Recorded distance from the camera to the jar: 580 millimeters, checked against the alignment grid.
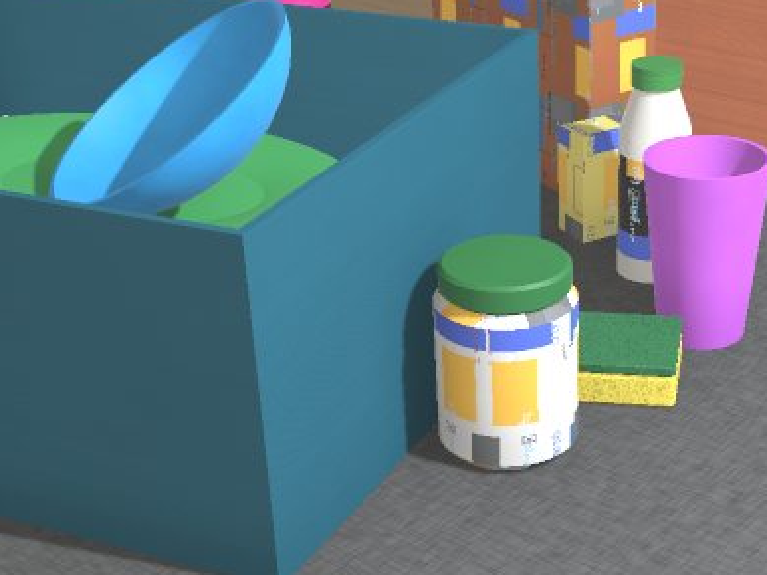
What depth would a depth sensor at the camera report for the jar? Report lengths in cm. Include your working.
Distance from the camera = 58.0 cm, as given
There's nothing to calculate: the depth is 58.0 cm.
